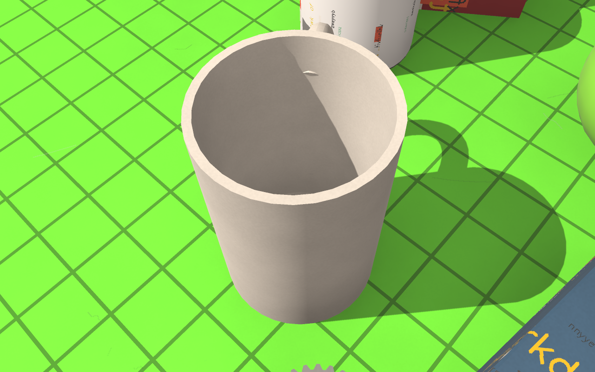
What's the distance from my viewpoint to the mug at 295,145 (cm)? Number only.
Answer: 22.3
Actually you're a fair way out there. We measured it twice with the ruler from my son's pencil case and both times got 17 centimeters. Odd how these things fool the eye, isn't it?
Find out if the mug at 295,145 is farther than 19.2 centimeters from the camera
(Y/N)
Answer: N
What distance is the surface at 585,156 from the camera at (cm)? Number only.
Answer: 20.4
